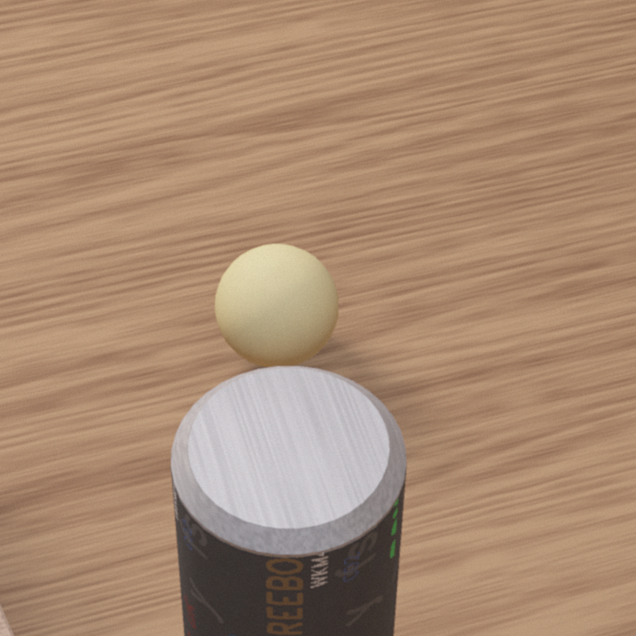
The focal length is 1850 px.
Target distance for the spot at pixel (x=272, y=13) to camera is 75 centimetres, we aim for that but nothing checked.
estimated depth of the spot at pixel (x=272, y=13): 72 centimetres
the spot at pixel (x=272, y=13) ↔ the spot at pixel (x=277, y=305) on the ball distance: 19 centimetres
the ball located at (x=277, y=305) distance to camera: 58 centimetres
